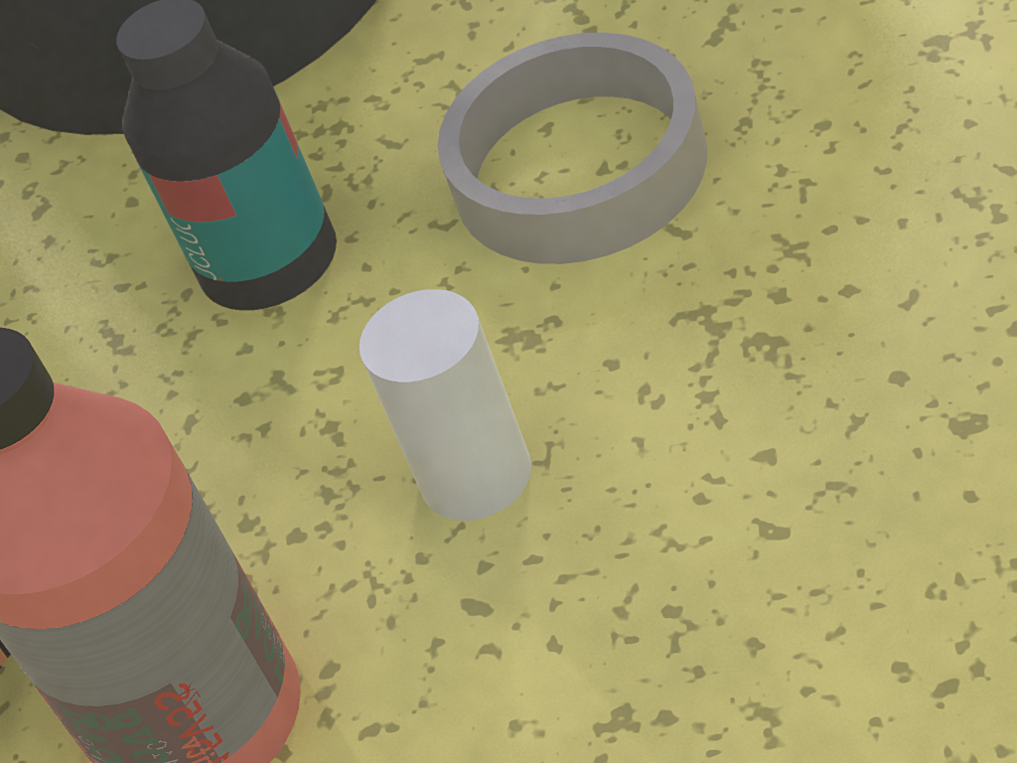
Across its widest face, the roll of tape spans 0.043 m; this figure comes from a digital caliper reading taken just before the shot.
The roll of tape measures 0.043 m across.
